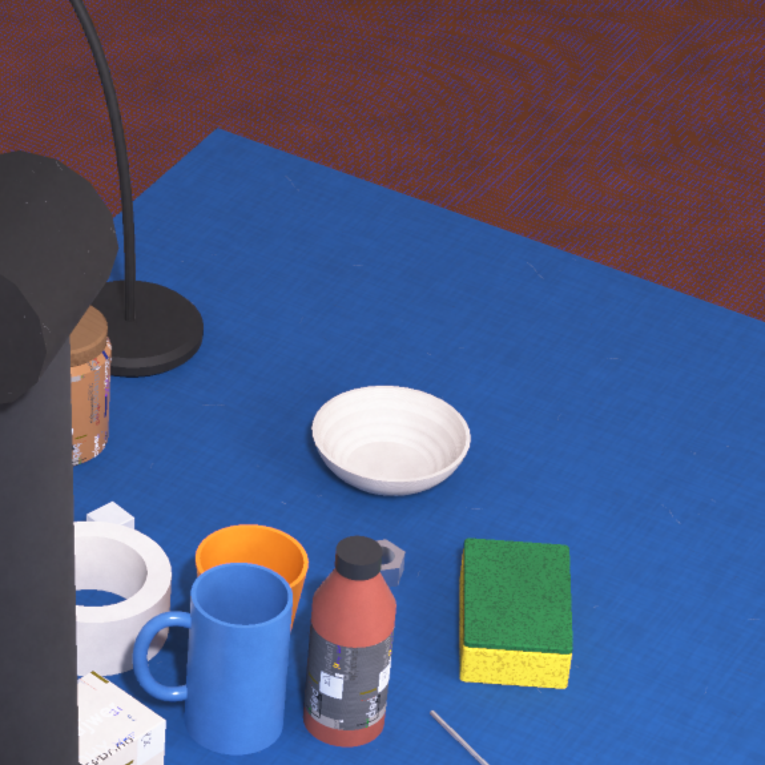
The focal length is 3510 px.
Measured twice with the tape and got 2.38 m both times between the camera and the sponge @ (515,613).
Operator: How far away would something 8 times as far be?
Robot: 19.04 m
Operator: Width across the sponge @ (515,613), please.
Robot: 0.08 m
